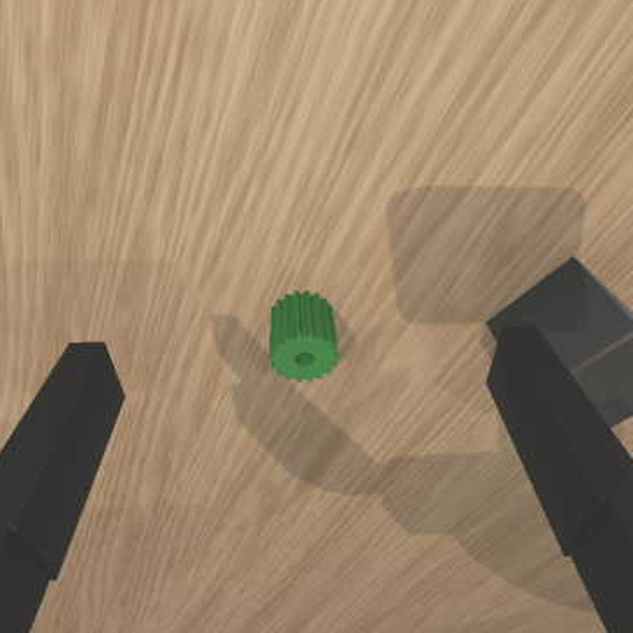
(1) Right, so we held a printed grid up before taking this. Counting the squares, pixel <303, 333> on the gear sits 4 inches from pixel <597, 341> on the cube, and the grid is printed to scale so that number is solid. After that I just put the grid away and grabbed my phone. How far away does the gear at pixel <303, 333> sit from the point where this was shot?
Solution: 7 inches
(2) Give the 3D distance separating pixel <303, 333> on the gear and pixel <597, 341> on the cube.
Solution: 4 inches
